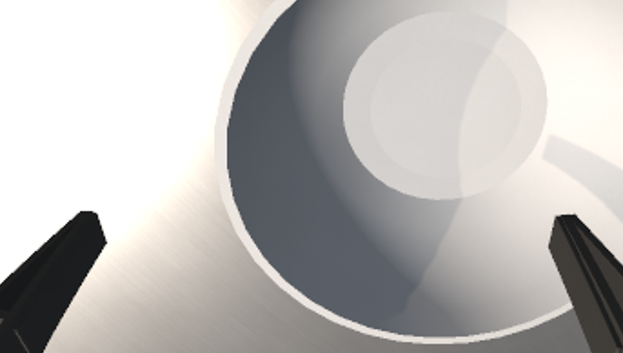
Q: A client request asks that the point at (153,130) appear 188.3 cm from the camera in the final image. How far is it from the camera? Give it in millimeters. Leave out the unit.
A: 169
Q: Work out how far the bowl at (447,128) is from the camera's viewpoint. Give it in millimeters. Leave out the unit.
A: 150
